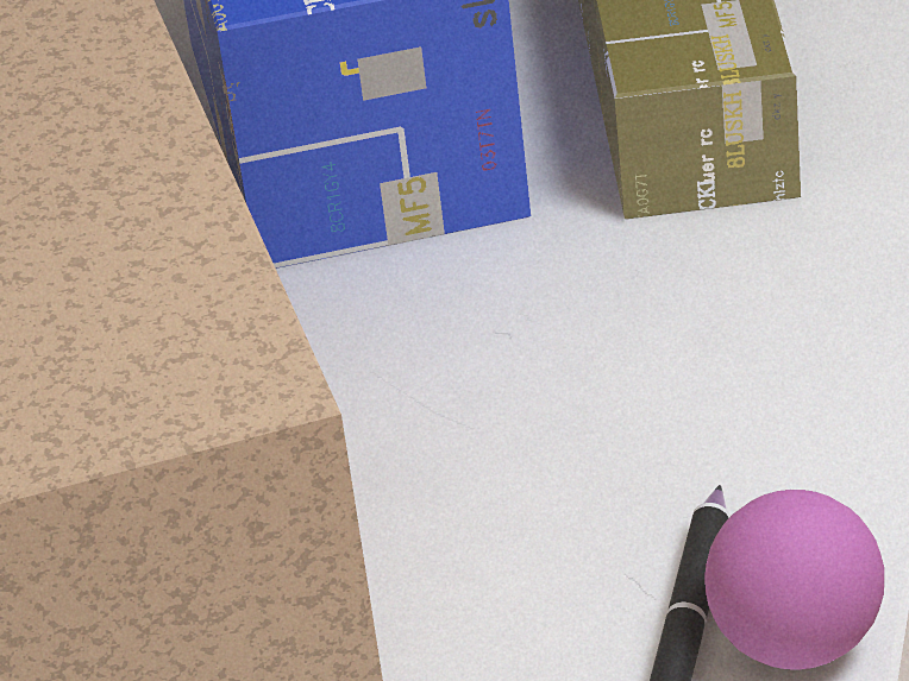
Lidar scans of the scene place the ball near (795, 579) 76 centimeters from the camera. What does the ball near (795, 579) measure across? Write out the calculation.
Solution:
Depth = 76.0 cm (from the question)
Endpoints: (704, 579), (884, 579)
Size in pixels = 884 − 704 = 180 px
Focal length ≈ 3460 px
Physical size = depth × size in pixels ÷ focal length = 76.0 × 180 ÷ 3460 = 4.0 cm
